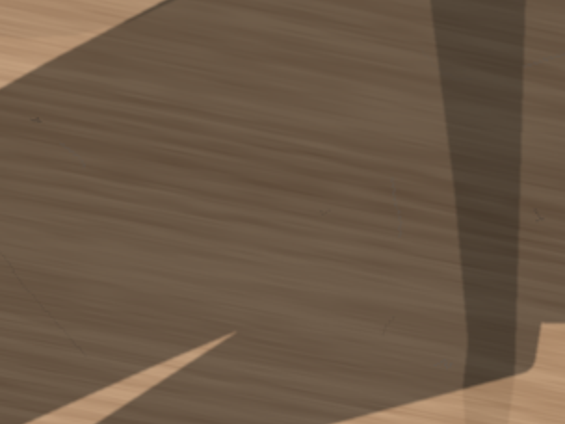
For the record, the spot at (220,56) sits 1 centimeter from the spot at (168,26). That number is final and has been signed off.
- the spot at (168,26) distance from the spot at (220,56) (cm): 1
